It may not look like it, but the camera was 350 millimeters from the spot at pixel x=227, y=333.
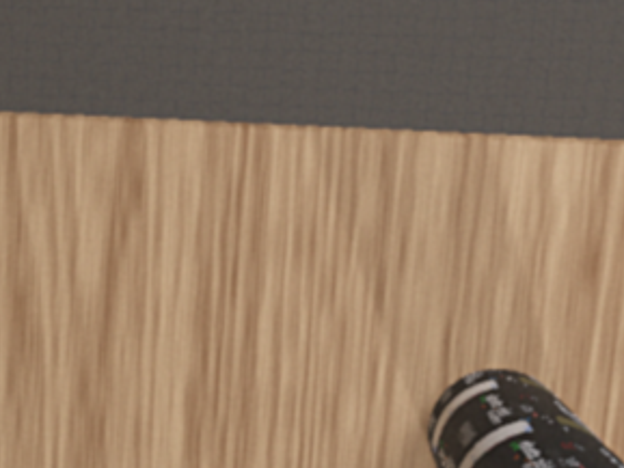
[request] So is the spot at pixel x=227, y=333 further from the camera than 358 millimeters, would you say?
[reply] No
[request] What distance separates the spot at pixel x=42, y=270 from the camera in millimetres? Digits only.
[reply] 349
